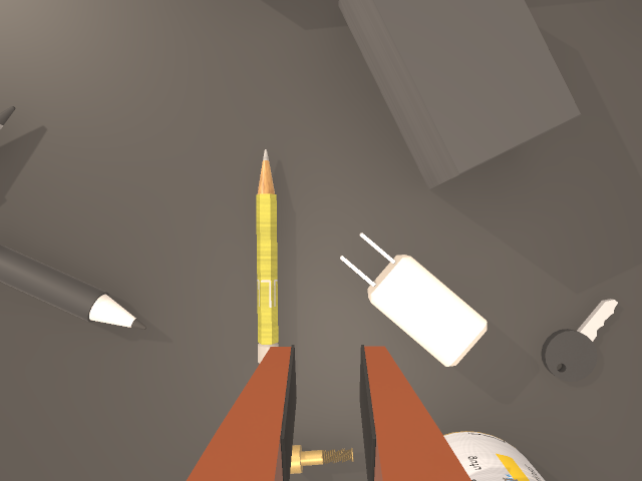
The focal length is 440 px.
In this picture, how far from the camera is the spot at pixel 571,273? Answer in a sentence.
The z-distance from the camera to the spot at pixel 571,273 is 19.5 cm.
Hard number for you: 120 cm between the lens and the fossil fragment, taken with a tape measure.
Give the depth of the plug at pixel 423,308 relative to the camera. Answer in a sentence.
Measured from the camera, the plug at pixel 423,308 is 17.4 cm away.
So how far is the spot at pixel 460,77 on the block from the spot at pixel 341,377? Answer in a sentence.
A straight line from the spot at pixel 460,77 on the block to the spot at pixel 341,377 would be 13.4 cm long.
